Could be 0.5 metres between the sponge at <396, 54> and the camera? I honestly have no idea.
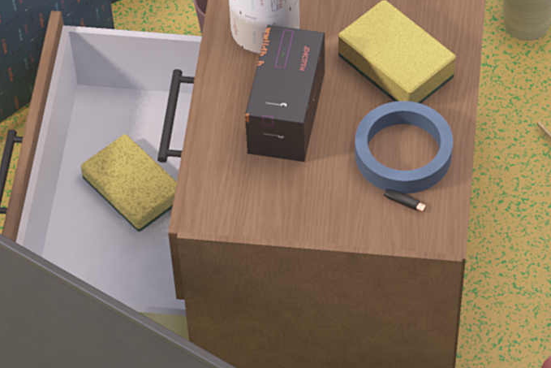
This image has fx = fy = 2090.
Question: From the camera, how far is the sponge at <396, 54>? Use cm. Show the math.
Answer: Actual span ~ 7.8 cm
Endpoints: (373, 83), (419, 26)
Apparent span = sqrt((419 - 373)**2 + (83 - 26)**2) = 73 px
Distance = focal length * actual span / apparent span = 2090 * 7.8 / 73 = 223.3 cm
